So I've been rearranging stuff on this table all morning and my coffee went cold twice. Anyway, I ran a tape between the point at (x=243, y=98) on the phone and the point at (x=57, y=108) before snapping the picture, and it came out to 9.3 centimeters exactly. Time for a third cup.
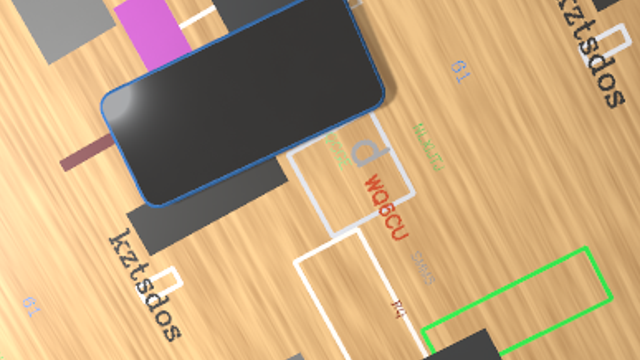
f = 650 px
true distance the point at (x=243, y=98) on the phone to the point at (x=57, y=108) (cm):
9.3
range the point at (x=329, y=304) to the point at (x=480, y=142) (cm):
10.8
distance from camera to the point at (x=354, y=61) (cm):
31
